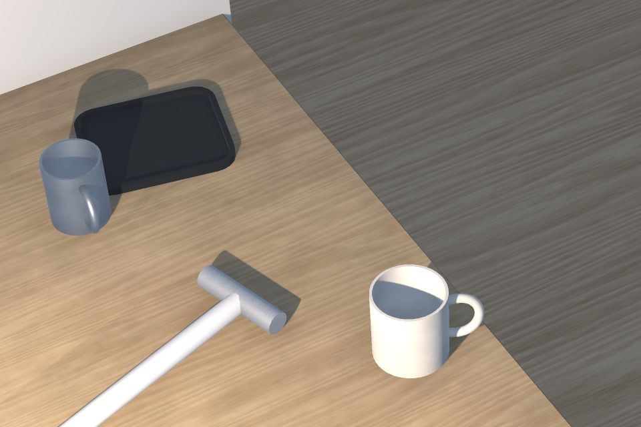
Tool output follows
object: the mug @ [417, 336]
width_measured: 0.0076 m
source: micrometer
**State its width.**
I think there's been a mix-up: it looks like 0.11 m, not 0.0076 m.

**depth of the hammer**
Close to 1.96 m.

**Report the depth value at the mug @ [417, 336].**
1.89 m.

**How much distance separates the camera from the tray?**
Roughly 2.23 m.

